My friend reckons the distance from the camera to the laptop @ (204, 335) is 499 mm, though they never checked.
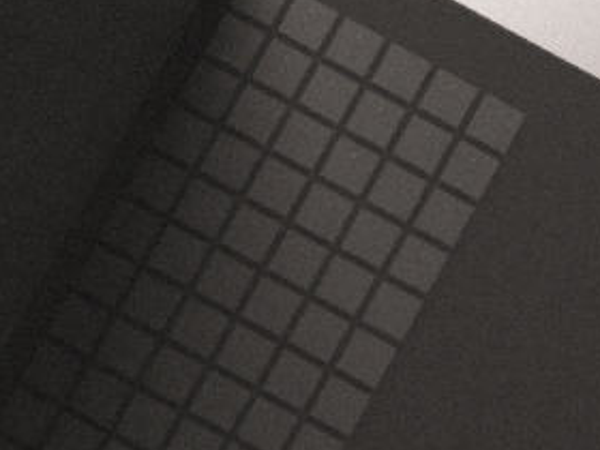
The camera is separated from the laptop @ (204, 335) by 824 mm.
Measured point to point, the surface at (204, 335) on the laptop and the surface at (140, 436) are 42 mm apart.
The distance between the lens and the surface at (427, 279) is 821 mm.
